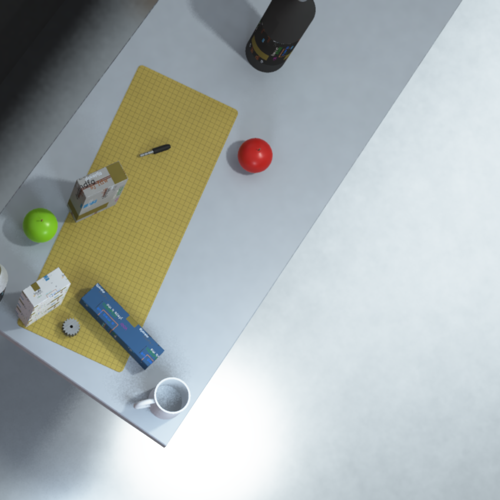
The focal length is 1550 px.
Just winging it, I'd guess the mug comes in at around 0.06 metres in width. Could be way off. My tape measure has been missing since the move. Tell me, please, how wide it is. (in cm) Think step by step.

Depth ≈ 296.5 cm
Edges: (152, 412), (185, 384)
Apparent size = √((185 - 152)² + (412 - 384)²) = 43 px
Physical size = depth · apparent size / focal length = 296.5 · 43 / 1550 = 8.2 cm
